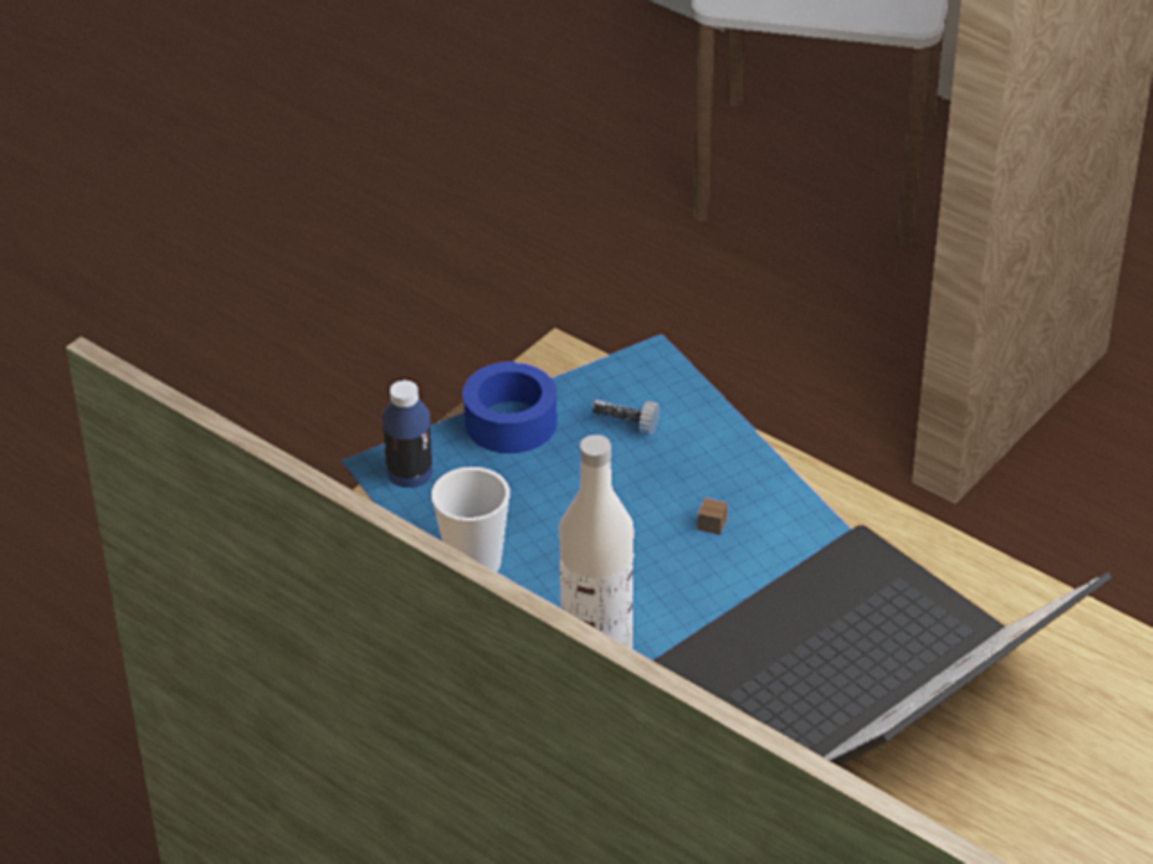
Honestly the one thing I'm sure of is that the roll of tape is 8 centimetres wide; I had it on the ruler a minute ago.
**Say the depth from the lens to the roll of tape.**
231 centimetres

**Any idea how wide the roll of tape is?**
8 centimetres

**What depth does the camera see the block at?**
224 centimetres

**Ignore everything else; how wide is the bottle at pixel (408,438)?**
4 centimetres

